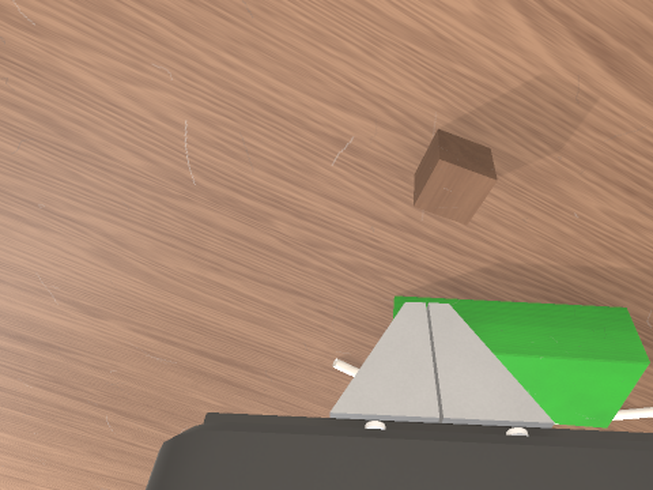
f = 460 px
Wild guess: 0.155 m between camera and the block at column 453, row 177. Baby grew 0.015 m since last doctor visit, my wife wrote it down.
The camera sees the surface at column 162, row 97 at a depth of 0.201 m.
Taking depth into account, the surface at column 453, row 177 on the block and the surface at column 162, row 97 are 0.128 m apart.
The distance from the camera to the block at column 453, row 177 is 0.175 m.
